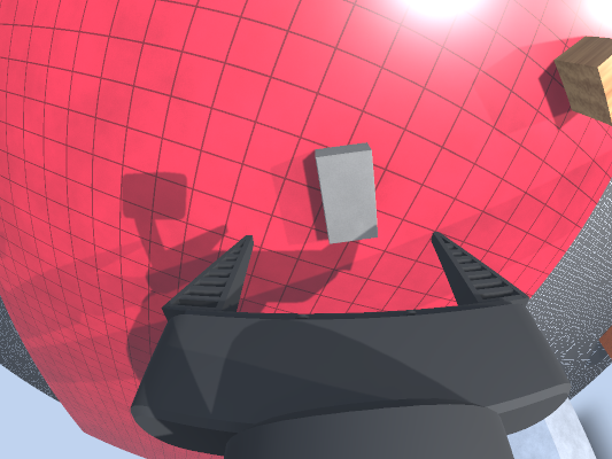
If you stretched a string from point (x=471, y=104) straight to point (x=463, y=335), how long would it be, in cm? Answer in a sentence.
Point (x=471, y=104) and point (x=463, y=335) are 16 cm apart.
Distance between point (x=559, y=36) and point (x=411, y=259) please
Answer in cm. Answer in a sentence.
The 3D distance between point (x=559, y=36) and point (x=411, y=259) comes to 21.6 cm.
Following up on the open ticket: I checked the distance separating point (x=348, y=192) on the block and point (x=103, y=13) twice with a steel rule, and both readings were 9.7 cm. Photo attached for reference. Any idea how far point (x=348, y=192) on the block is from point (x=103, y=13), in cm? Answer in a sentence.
Measured point to point, point (x=348, y=192) on the block and point (x=103, y=13) are 9.7 cm apart.
